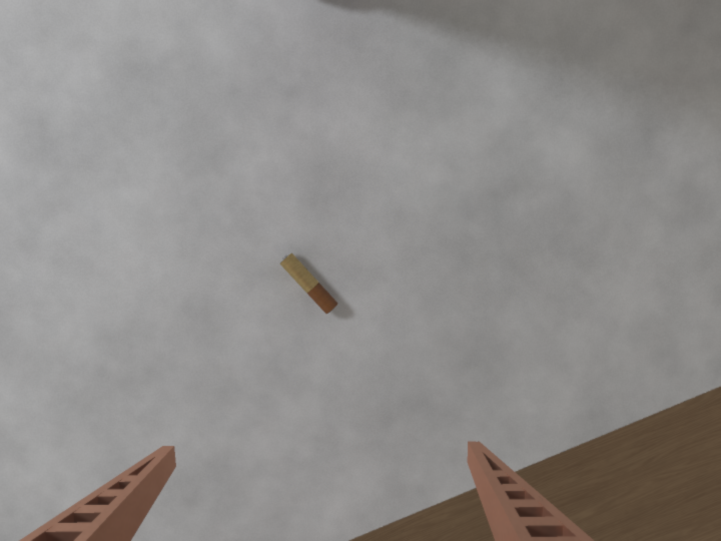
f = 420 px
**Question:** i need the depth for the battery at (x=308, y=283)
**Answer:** In camera coordinates, the battery at (x=308, y=283) has a depth of 26.5 centimetres.

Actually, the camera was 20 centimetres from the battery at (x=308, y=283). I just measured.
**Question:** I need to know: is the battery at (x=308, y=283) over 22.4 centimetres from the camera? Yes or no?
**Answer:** No

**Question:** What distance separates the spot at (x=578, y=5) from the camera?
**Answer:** The z-distance from the camera to the spot at (x=578, y=5) is 19.3 centimetres.

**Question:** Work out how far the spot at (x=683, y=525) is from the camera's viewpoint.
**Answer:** The range from the camera to the spot at (x=683, y=525) is 90.1 centimetres.

